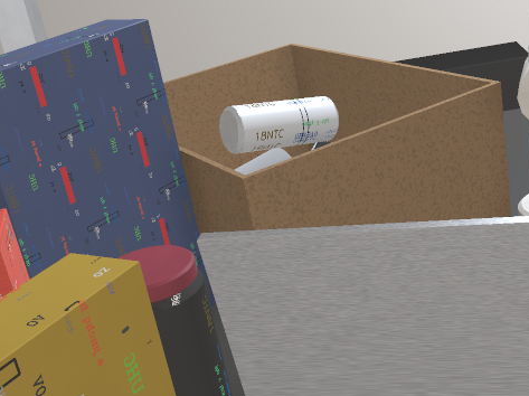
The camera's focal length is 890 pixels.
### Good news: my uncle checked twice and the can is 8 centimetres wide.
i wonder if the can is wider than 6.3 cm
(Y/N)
Y

